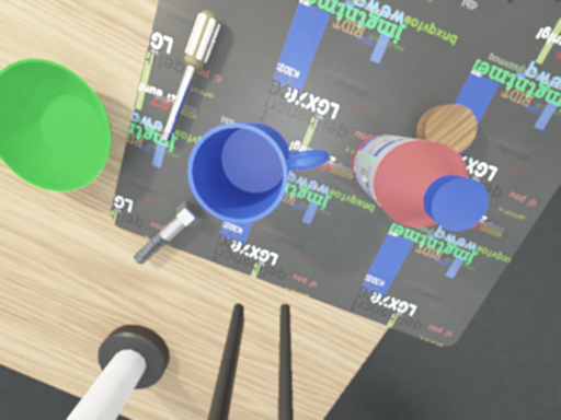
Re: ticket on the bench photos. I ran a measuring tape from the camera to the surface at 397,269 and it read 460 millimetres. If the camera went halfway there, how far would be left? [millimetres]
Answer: 230 millimetres.
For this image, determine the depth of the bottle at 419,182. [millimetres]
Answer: 240 millimetres.
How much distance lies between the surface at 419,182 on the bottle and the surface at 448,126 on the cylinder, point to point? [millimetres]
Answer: 180 millimetres.
